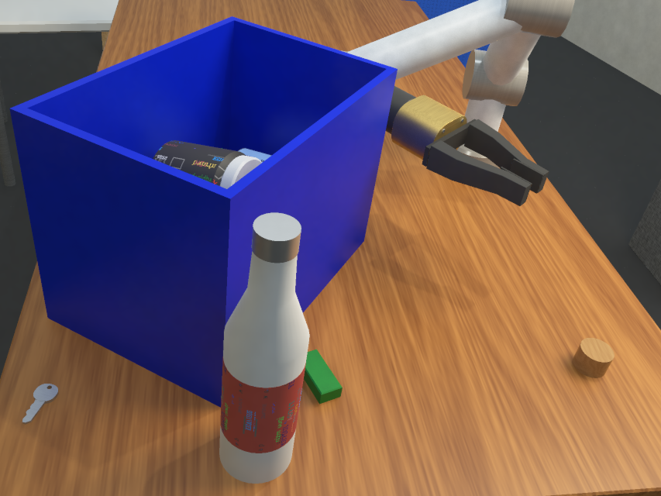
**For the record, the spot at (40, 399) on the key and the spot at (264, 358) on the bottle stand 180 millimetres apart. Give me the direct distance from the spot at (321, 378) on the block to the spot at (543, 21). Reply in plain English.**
Measured point to point, the spot at (321, 378) on the block and the spot at (543, 21) are 362 millimetres apart.

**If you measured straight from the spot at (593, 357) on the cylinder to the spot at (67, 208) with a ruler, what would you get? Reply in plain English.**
The distance from the spot at (593, 357) on the cylinder to the spot at (67, 208) is 383 millimetres.

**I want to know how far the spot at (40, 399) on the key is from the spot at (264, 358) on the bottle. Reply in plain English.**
Taking depth into account, the spot at (40, 399) on the key and the spot at (264, 358) on the bottle are 180 millimetres apart.

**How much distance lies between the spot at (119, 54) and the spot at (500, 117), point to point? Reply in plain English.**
The vector from the spot at (119, 54) to the spot at (500, 117) has a length of 493 millimetres.

